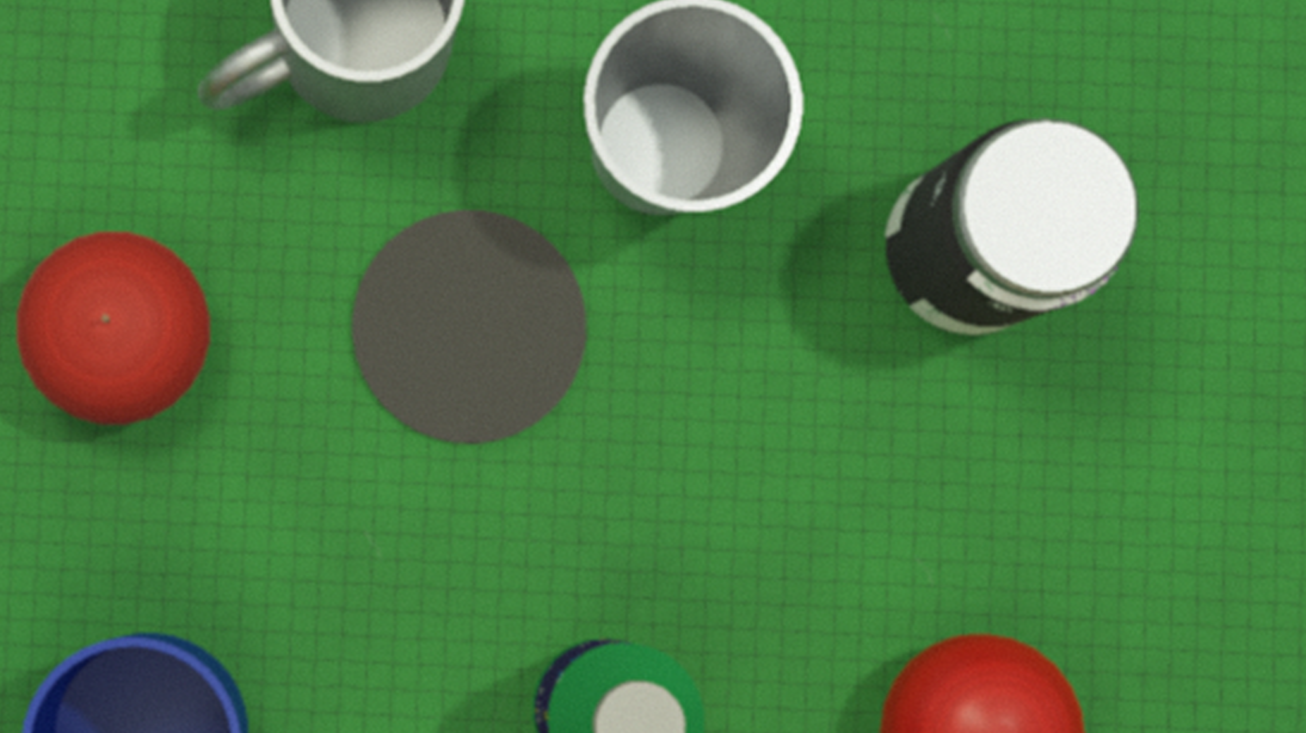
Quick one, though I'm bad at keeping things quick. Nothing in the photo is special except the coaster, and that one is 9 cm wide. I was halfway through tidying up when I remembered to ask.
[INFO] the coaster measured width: 9 cm
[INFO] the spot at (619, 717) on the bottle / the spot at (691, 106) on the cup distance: 27 cm
